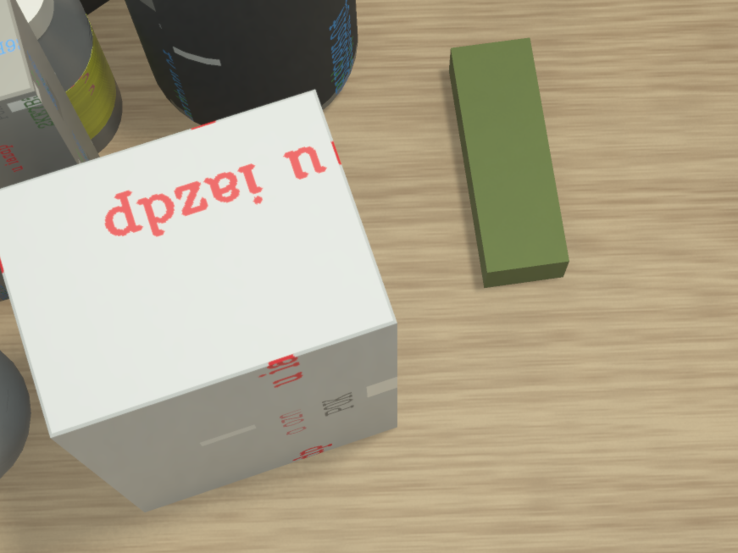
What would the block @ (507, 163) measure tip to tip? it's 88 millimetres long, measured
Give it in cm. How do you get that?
Real size ≈ 8.8 cm (from the question)
So the length is 8.8 cm.
